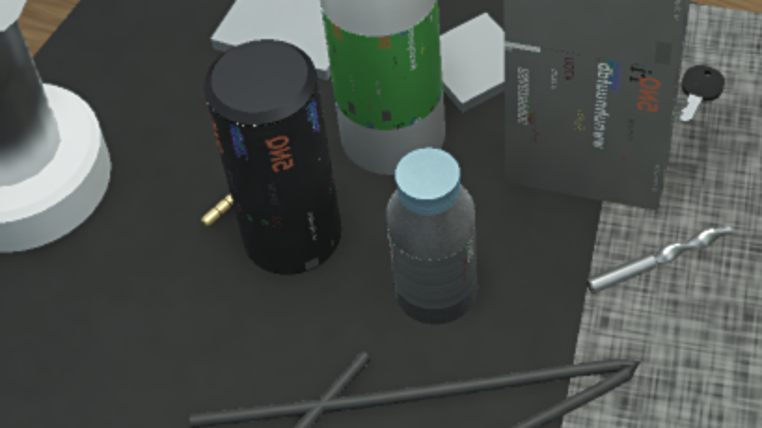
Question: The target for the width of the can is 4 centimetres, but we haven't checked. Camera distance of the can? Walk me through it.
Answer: Actual size ≈ 5.1 cm
Endpoints: (223, 167), (327, 146)
Size in pixels = sqrt((327 - 223)^2 + (167 - 146)^2) = 106 px
Focal length ≈ 1420 px
Distance = focal length * actual size / size in pixels = 1420 * 5.1 / 106 = 68.3 cm
